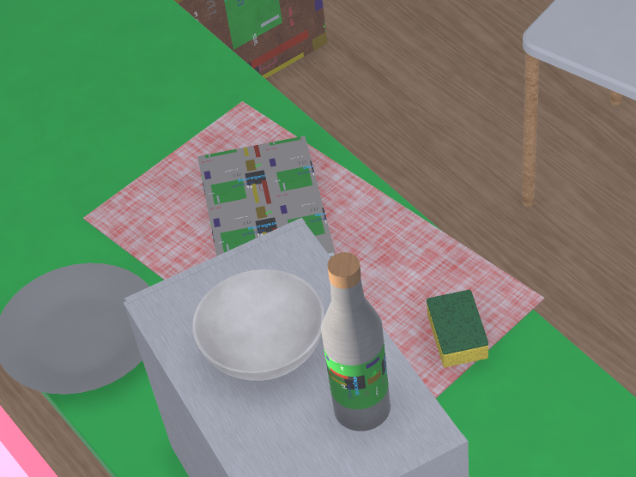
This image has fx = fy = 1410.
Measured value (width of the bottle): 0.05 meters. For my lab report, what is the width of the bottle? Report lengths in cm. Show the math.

Physical size = 5.0 cm (from the question)
Answer: 5.0 cm
